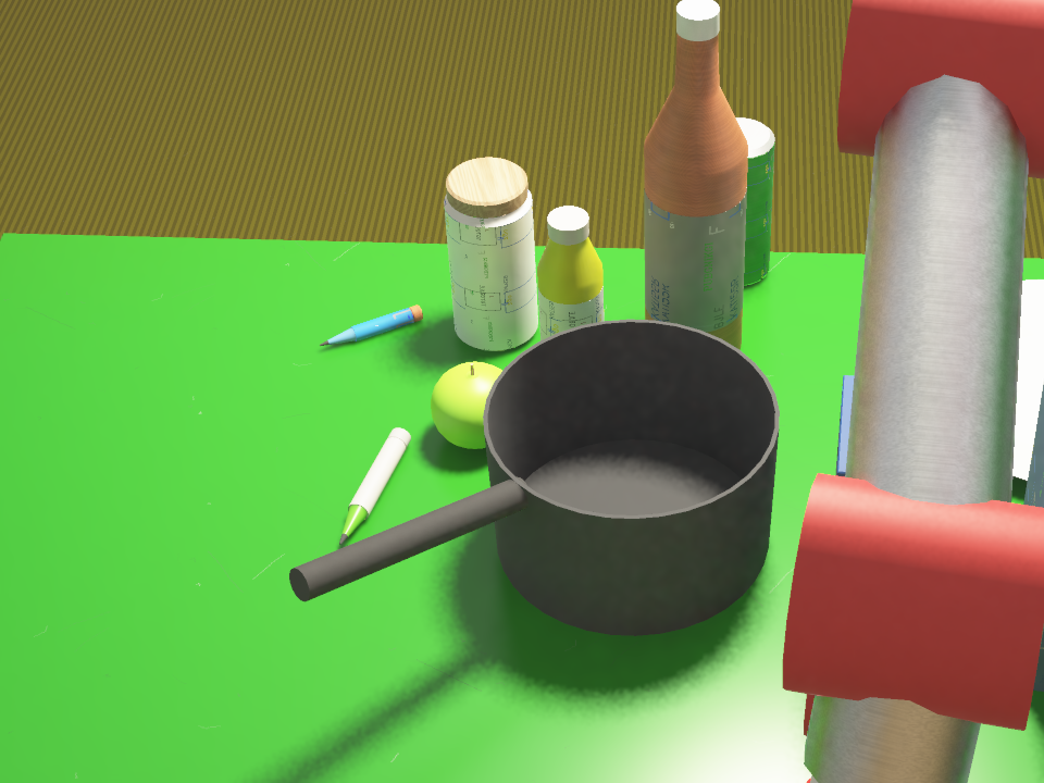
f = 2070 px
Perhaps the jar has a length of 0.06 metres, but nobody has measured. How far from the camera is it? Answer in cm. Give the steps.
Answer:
Actual size ≈ 15.3 cm
Opposite edges: (485, 157), (495, 351)
Size in pixels = √((495 − 485)² + (351 − 157)²) = 194 px
Depth = focal length × actual size / size in pixels = 2070 × 15.3 / 194 = 163.3 cm
